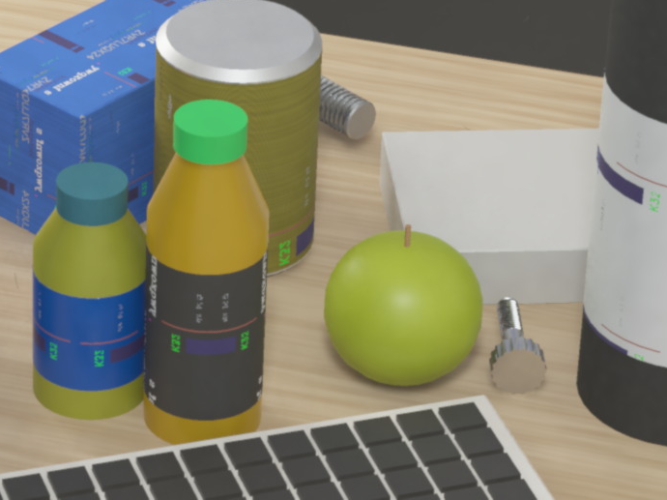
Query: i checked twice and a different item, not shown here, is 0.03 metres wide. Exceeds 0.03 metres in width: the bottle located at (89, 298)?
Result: Yep
